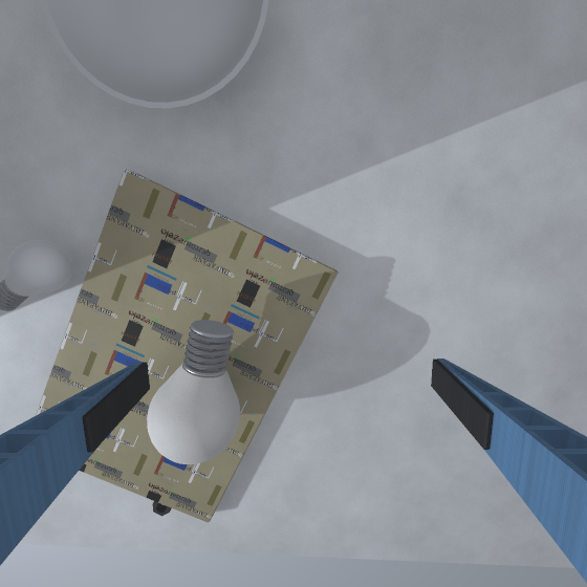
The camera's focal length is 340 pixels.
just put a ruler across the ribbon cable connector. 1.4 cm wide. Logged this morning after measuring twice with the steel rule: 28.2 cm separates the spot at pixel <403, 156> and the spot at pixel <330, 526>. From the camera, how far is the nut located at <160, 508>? 26.6 cm.
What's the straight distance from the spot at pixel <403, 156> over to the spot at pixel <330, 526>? 28.2 cm.
